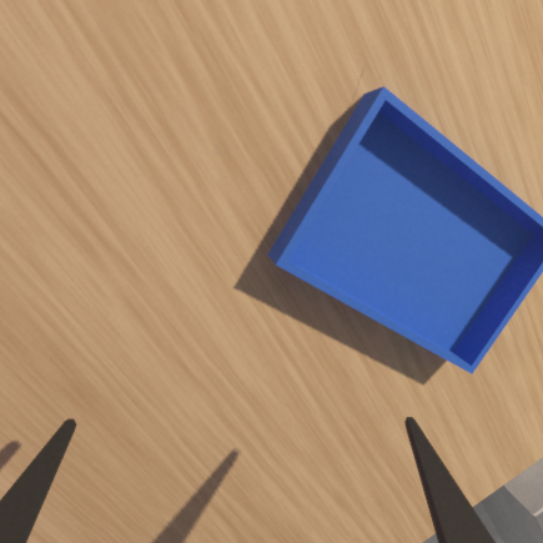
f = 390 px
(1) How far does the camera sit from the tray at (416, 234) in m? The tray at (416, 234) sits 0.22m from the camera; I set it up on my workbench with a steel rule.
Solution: 0.22m
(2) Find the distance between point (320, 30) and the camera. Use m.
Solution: approximately 0.185m
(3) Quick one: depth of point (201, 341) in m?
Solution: approximately 0.216m
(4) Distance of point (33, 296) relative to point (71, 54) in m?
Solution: approximately 0.111m
